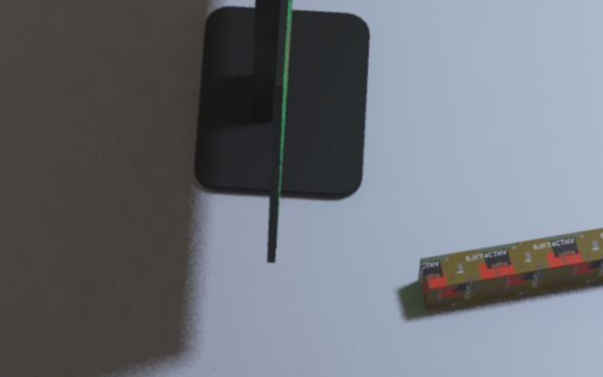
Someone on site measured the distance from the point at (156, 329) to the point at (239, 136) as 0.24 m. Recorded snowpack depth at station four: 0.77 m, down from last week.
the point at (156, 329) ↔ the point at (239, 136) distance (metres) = 0.24
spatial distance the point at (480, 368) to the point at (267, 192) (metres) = 0.29
